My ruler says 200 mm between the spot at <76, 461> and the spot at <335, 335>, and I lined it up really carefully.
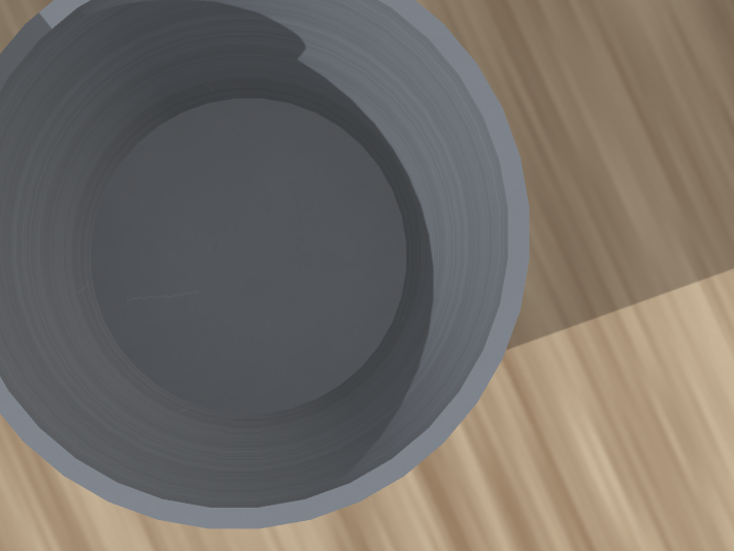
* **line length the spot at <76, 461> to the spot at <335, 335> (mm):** 200
